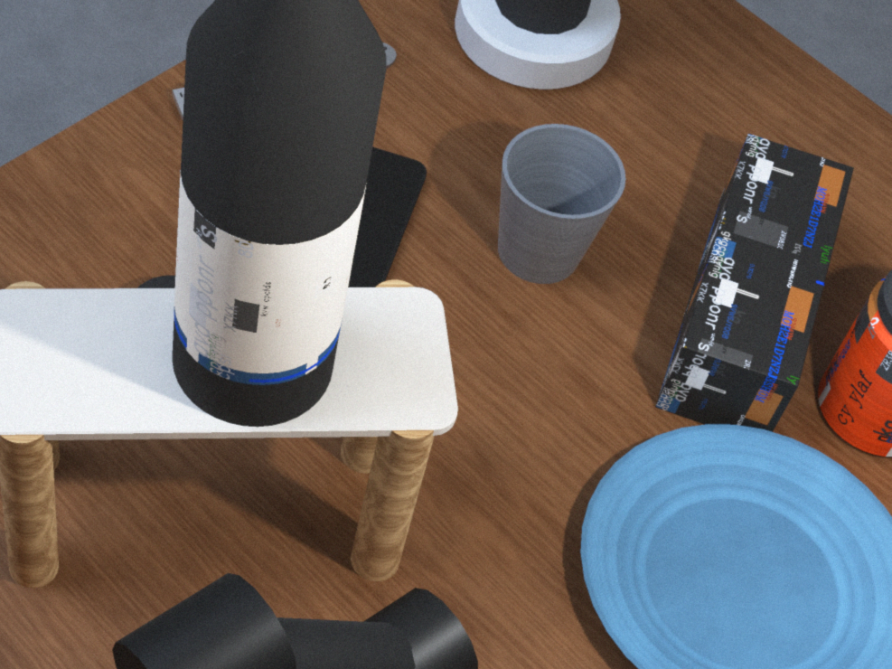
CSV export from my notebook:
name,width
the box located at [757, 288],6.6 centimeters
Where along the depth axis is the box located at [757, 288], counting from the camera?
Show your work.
Actual size: about 6.6 cm (given)
Endpoints: (697, 270), (817, 307)
Size in pixels = sqrt((817 - 697)^2 + (307 - 270)^2) = 126 px
Focal length: about 1780 px
Depth = focal length * actual size / size in pixels = 1780 * 6.6 / 126 = 93.2 cm
